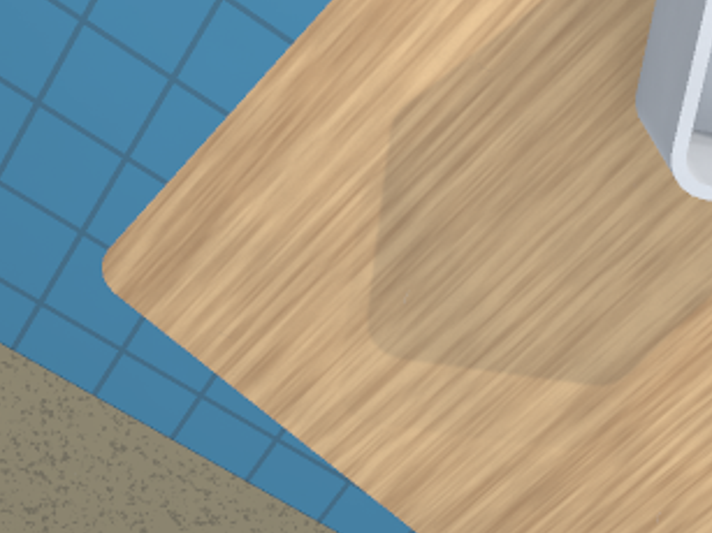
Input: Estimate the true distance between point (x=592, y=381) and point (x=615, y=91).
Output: Approx. 130 mm.
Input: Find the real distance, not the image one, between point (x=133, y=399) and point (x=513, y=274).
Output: Approx. 181 mm.
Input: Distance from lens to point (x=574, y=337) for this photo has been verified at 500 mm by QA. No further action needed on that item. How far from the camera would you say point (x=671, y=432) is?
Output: Approx. 513 mm.
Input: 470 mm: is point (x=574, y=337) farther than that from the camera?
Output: Yes.
